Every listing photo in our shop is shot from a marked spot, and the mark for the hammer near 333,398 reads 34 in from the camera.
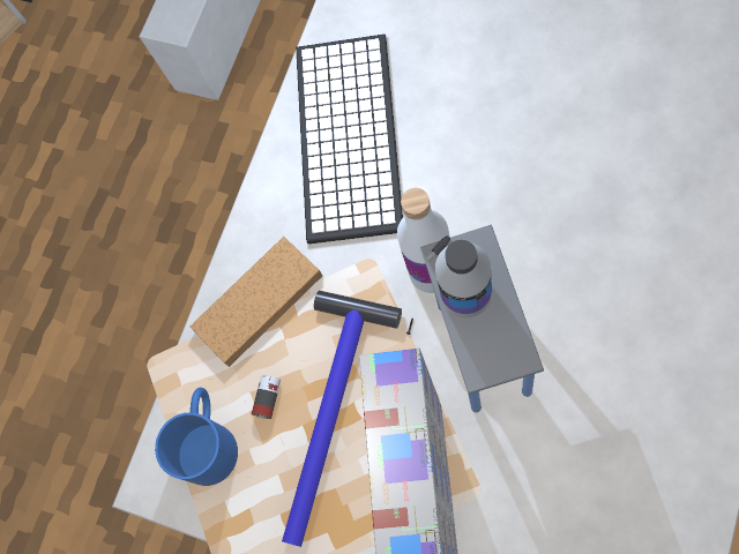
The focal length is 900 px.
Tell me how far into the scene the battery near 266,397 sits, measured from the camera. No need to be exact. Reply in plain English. The camera is 34 in from the battery near 266,397.
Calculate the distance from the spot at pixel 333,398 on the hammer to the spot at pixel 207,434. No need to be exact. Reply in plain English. Straight line: 5 in.
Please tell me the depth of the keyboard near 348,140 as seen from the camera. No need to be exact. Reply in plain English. The depth is 38 in.
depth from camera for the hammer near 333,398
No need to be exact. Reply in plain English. It's 34 in.
